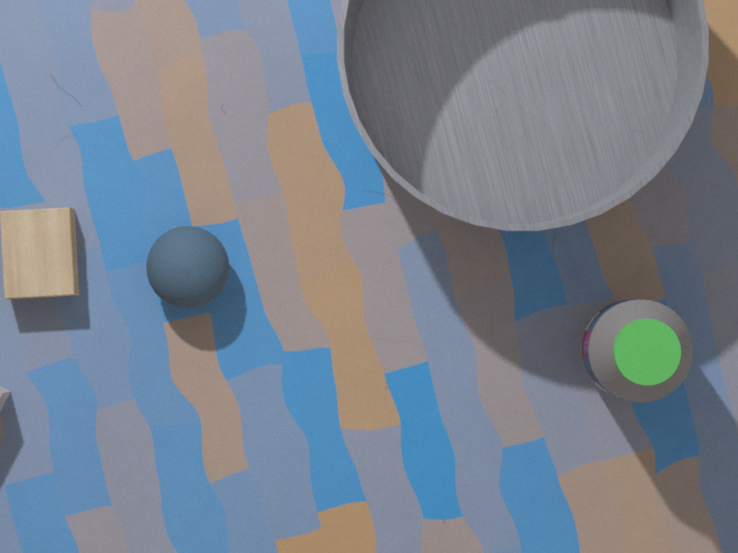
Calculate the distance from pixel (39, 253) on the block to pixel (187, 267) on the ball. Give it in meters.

around 0.08 m

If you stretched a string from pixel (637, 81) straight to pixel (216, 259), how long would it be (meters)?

around 0.22 m

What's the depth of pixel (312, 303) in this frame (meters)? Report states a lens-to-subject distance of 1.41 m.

1.41 m

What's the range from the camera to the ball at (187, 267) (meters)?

around 1.37 m

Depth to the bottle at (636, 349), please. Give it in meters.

around 1.3 m

